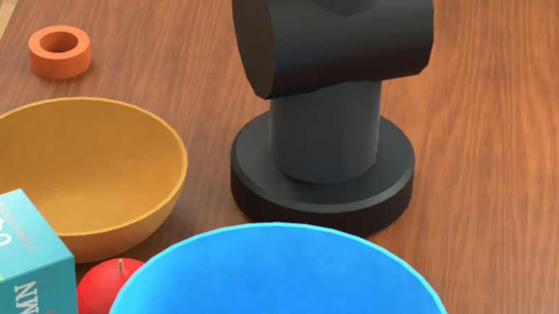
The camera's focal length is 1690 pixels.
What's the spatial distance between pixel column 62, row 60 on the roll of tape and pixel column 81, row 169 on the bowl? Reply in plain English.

The vector from pixel column 62, row 60 on the roll of tape to pixel column 81, row 169 on the bowl has a length of 14 centimetres.

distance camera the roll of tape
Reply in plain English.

The camera is separated from the roll of tape by 136 centimetres.

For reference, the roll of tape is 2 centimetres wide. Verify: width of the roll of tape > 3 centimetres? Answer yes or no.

no

